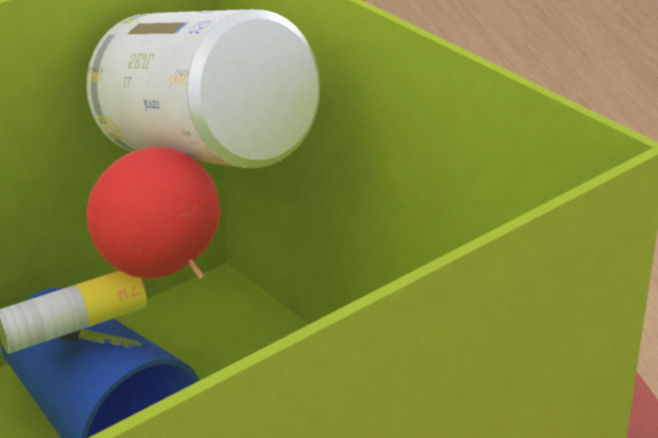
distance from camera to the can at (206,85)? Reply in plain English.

Somewhere near 64.5 centimeters.

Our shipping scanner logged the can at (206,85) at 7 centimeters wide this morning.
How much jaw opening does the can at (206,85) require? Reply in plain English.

7 centimeters wide.

